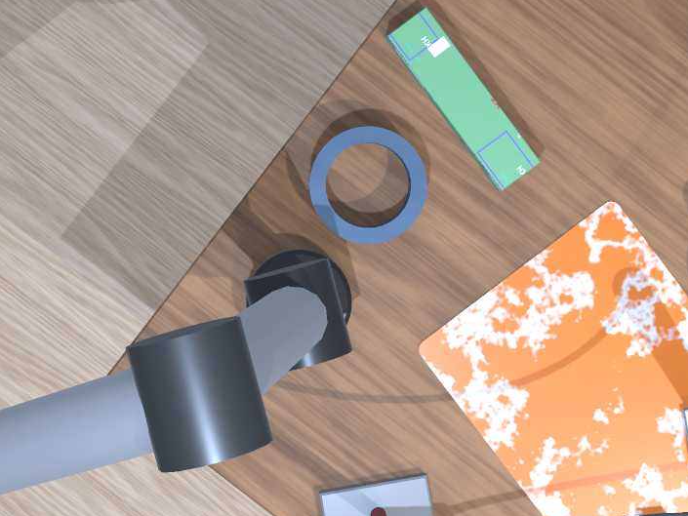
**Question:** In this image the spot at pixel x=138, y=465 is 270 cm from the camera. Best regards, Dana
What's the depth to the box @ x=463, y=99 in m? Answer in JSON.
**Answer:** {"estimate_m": 1.74}

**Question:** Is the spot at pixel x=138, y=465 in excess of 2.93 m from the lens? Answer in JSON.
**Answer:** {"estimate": false}

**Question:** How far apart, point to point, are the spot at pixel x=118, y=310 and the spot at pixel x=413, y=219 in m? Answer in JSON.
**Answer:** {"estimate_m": 1.03}

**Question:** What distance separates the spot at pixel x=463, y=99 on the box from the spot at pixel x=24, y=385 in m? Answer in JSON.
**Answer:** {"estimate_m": 1.14}

